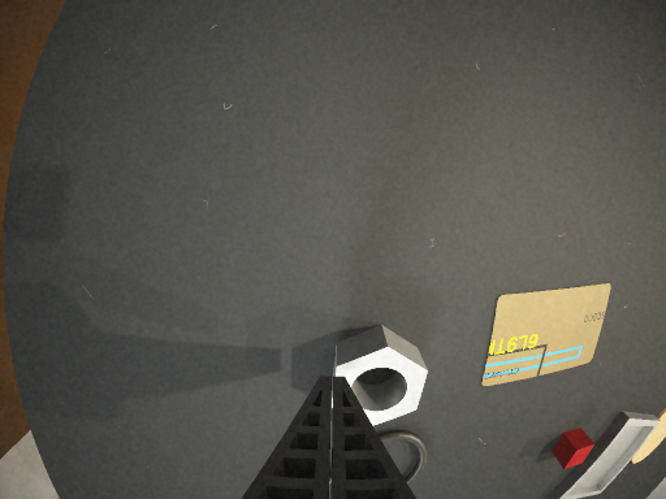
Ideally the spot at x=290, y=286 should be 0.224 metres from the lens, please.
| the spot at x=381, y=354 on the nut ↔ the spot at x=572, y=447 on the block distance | 0.181 metres. |
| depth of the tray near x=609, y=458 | 0.166 metres. |
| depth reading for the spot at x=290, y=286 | 0.133 metres. |
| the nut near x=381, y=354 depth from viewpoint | 0.117 metres. |
